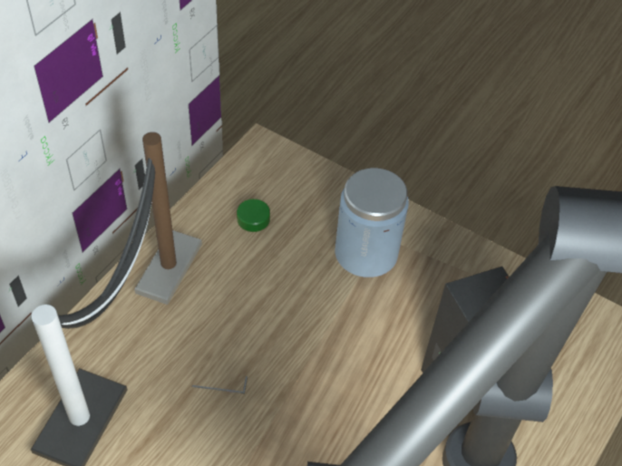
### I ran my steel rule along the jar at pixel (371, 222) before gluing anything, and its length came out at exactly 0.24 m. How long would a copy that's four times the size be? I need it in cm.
96 cm.

